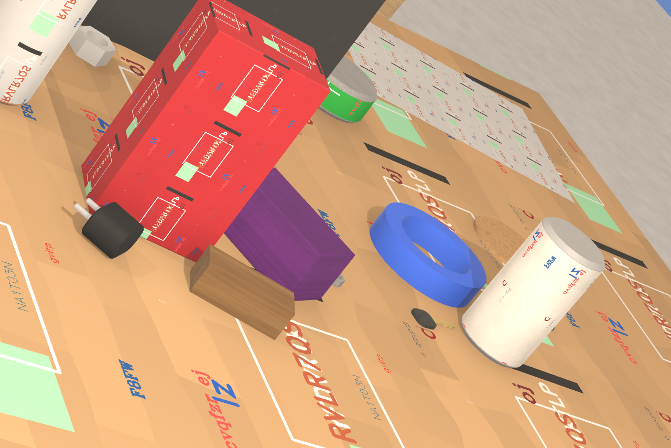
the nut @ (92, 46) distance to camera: 155 cm.
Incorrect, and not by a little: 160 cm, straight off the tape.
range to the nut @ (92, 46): 160 cm.
